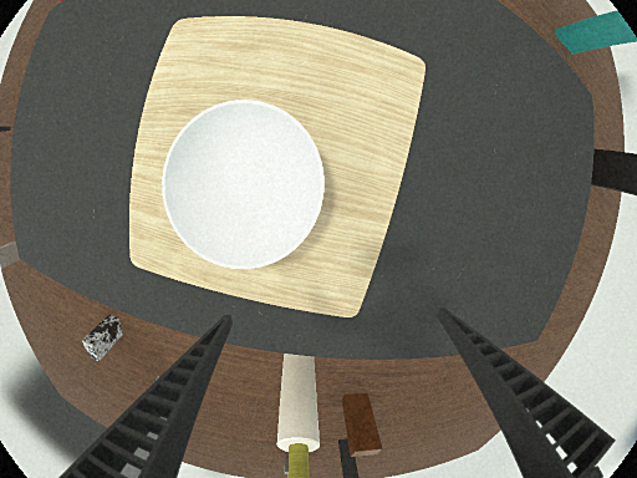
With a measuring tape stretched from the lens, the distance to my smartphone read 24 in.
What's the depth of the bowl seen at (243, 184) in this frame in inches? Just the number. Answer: 8.7
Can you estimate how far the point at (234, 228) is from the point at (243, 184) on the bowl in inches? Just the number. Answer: 1.8
